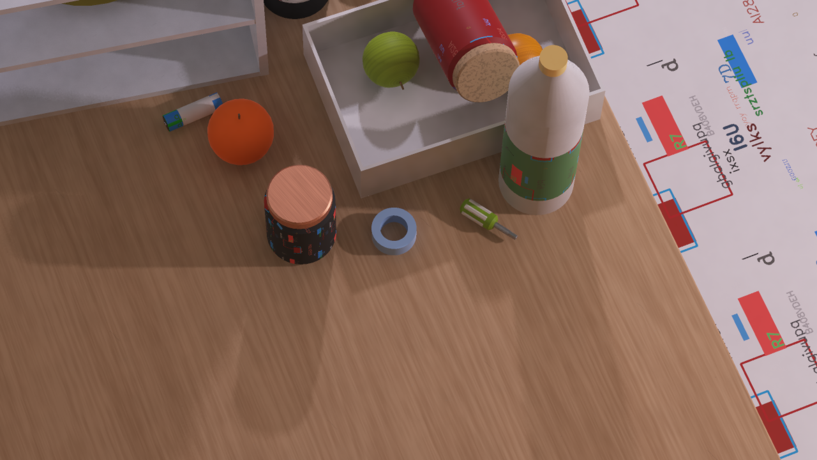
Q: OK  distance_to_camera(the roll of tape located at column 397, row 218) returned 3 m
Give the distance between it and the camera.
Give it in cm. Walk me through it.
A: Distance from the camera = 300.0 cm (your figure)
So the depth is 300.0 cm.
